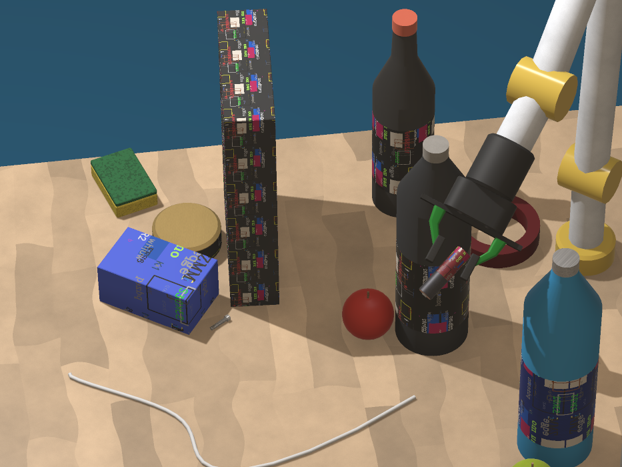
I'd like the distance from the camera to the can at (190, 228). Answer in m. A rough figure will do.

Looks like 4.3 metres.

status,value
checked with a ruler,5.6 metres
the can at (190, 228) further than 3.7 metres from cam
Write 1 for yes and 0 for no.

1

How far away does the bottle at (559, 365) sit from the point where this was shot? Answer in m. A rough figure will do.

That's 5.1 metres.

